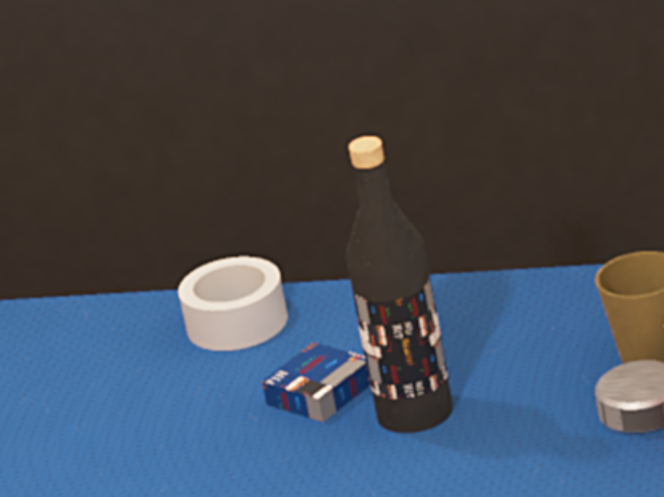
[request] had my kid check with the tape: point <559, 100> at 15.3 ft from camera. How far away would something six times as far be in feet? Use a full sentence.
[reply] That comes to 91.8 ft.
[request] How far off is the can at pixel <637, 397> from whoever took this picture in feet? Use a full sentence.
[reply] The depth at the can at pixel <637, 397> is 13.3 ft.
